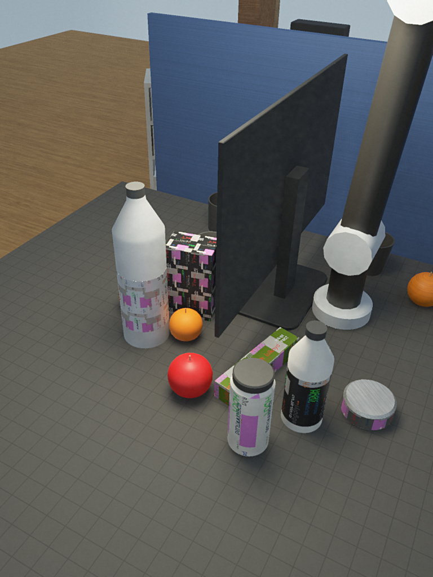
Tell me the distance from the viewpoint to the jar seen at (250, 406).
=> 741 millimetres
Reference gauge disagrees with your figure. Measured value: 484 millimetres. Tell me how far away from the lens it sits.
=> 484 millimetres
